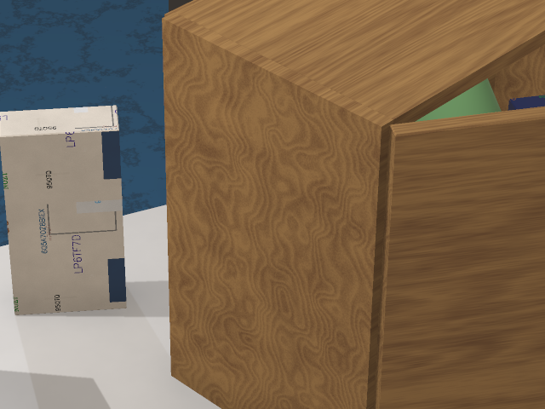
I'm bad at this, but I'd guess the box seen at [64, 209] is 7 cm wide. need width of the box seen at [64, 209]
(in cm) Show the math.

Depth ≈ 151.4 cm
Edges: (6, 213), (122, 206)
Apparent size = √((122 − 6)² + (213 − 206)²) = 116 px
Focal length ≈ 1850 px
Physical size = depth × apparent size / focal length = 151.4 × 116 / 1850 = 9.5 cm
